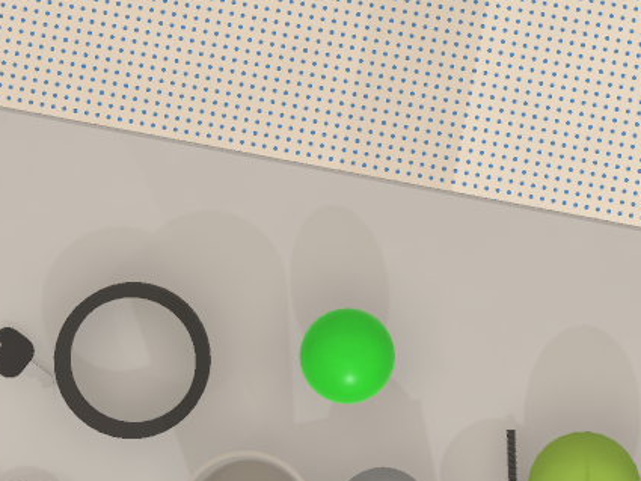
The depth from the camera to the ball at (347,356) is 231 centimeters.
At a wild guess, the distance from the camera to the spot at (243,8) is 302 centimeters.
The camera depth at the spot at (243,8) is 320 centimeters.
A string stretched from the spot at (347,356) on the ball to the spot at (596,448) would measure 16 centimeters.
